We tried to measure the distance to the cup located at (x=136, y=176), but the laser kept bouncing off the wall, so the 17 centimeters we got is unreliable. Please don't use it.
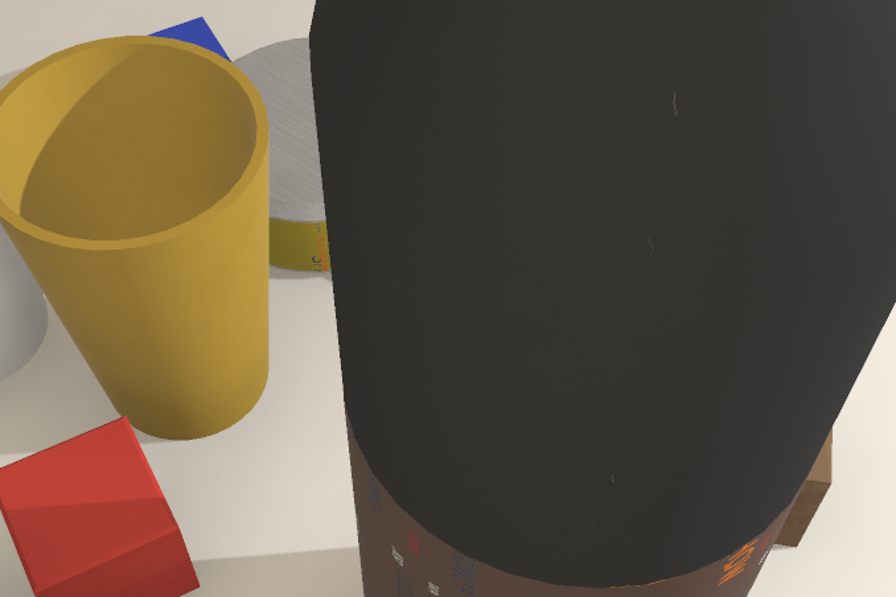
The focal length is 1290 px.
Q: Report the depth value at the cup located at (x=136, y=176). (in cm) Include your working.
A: Actual size ≈ 7.1 cm
Edge pixels: (46, 298), (269, 160)
Size in the image = √((269 - 46)² + (298 - 160)²) = 262 px
Depth = focal length · actual size / size in the image = 1290 · 7.1 / 262 = 35.0 cm
